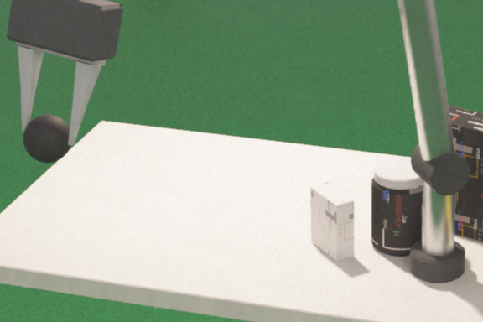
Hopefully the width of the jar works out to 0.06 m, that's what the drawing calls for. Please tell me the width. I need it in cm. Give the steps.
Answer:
Depth ≈ 213.7 cm
Opposite edges: (371, 206), (422, 207)
Span in the image = sqrt((422 - 371)^2 + (207 - 206)^2) = 51 px
Focal length ≈ 1570 px
True span = depth * span in the image / focal length = 213.7 * 51 / 1570 = 6.9 cm
